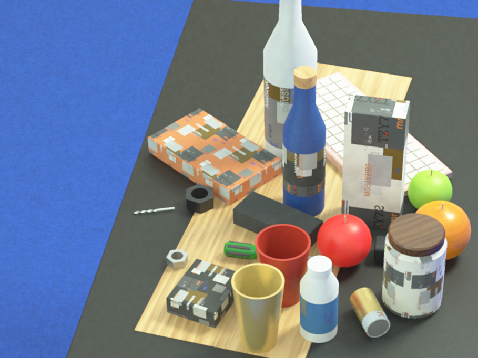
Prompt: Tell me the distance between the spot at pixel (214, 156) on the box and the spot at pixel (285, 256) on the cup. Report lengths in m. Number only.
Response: 0.26

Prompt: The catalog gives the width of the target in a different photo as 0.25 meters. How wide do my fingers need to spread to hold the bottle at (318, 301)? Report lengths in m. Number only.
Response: 0.05

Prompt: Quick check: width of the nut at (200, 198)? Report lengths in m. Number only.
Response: 0.04

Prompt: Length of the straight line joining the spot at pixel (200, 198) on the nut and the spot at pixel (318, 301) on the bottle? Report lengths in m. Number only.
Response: 0.34

